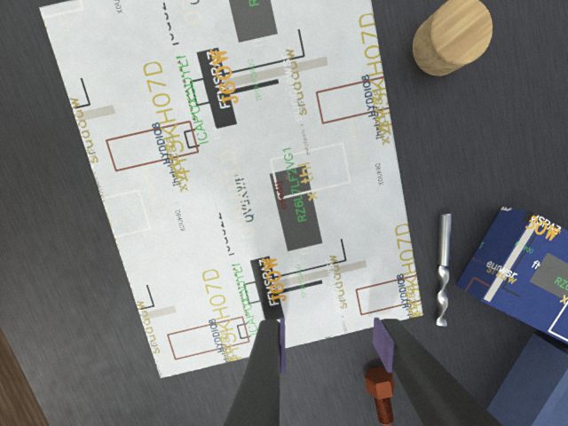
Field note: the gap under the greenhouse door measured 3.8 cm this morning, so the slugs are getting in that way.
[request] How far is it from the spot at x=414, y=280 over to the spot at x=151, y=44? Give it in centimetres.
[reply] 11.7 cm
